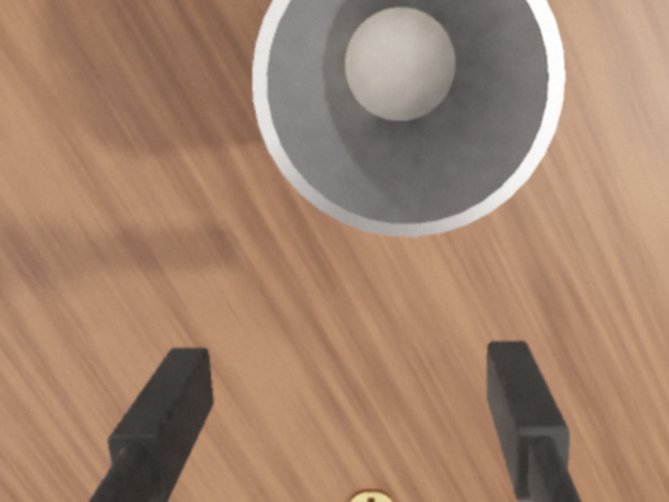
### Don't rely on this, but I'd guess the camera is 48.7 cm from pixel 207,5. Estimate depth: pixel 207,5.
25.3 cm

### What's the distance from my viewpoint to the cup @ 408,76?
25.1 cm

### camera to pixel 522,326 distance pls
28.2 cm

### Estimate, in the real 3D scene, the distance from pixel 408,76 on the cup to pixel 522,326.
11.3 cm

